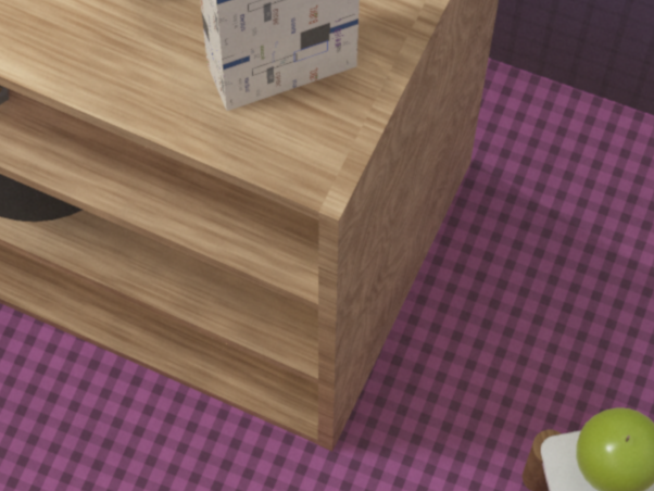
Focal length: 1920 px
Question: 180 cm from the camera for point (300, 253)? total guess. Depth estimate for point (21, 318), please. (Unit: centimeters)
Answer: 171 cm

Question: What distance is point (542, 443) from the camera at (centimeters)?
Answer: 157 cm

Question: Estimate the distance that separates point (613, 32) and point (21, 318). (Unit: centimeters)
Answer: 79 cm

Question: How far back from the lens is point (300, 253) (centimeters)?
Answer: 137 cm

